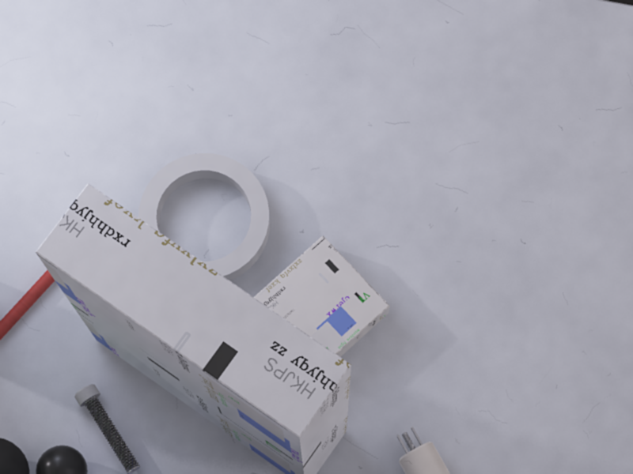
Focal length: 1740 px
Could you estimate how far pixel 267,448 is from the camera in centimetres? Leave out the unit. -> 127
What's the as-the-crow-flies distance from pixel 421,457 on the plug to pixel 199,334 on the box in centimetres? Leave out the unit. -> 31
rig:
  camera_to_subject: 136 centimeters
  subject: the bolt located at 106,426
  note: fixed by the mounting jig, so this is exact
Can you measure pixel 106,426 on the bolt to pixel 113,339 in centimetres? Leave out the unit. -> 11
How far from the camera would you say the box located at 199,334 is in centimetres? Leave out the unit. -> 108
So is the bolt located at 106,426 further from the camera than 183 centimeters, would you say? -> no
